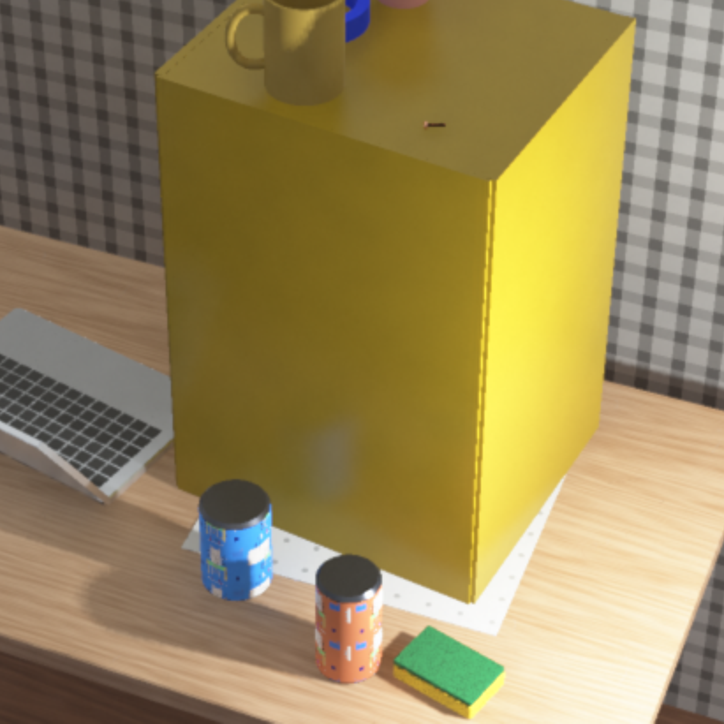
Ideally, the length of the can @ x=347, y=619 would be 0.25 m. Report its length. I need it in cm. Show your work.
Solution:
Distance from the camera ≈ 230.3 cm
Edges: (348, 555), (348, 682)
Size in the image = 682 − 555 = 127 px
Focal length ≈ 2330 px
True size = distance from the camera × size in the image / focal length = 230.3 × 127 / 2330 = 12.6 cm
